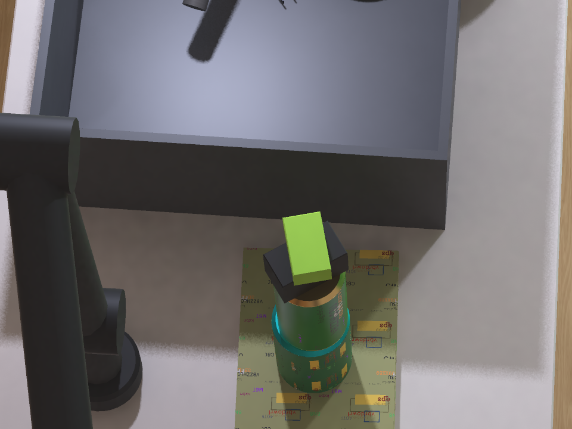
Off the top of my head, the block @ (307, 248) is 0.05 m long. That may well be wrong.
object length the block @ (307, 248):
0.06 m
